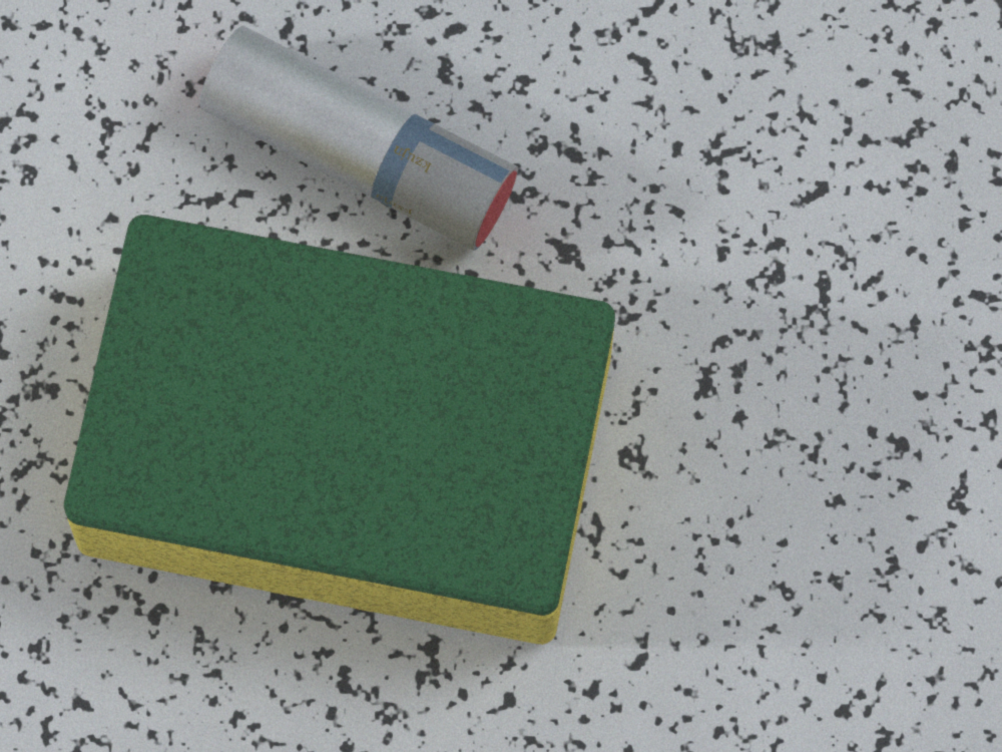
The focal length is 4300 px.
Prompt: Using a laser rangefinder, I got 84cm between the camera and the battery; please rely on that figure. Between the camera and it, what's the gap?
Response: The depth is 84cm.

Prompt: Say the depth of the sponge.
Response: The camera is 81.2cm from the sponge.

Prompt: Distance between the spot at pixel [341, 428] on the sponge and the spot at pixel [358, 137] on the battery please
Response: I get 6.4cm.

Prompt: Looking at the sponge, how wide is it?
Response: 6.7cm

